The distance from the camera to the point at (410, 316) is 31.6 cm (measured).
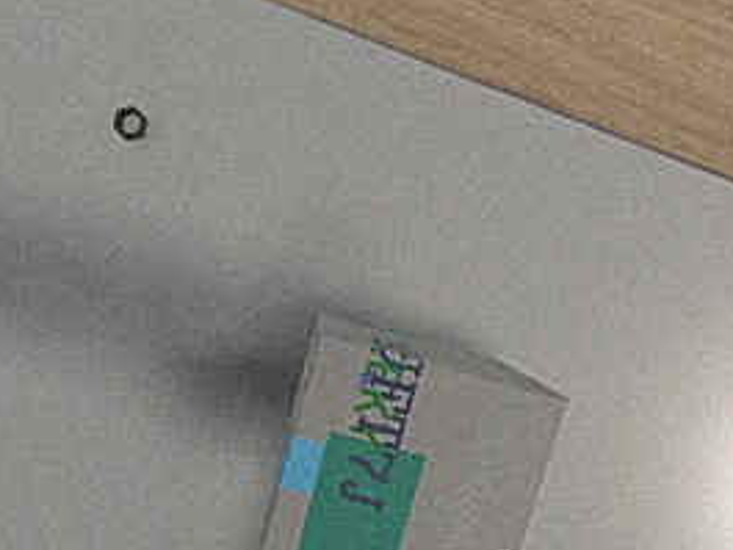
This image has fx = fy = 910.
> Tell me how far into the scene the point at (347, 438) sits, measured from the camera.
That's 22.2 cm.
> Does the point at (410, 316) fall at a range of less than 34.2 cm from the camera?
yes
